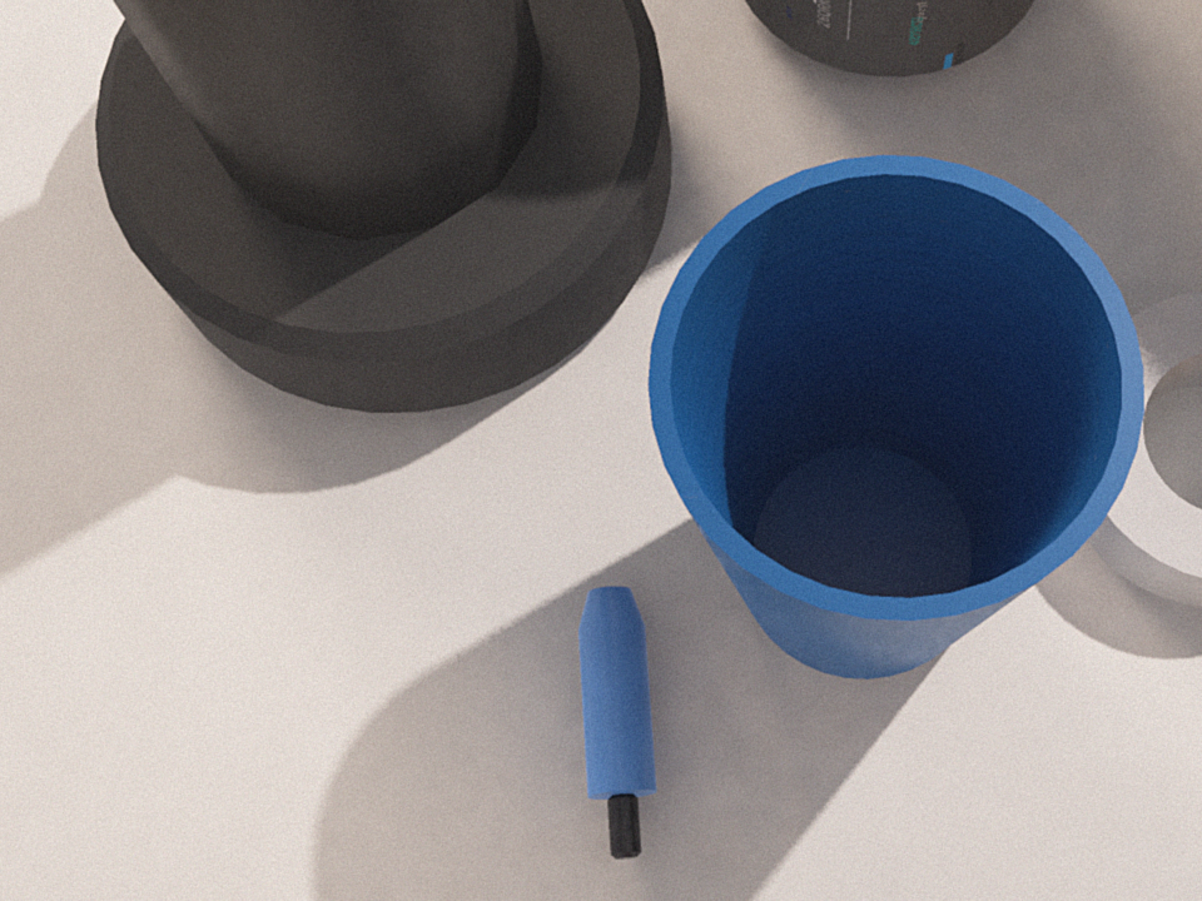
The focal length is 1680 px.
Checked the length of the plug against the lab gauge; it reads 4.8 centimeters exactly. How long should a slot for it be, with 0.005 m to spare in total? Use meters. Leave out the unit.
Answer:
0.053
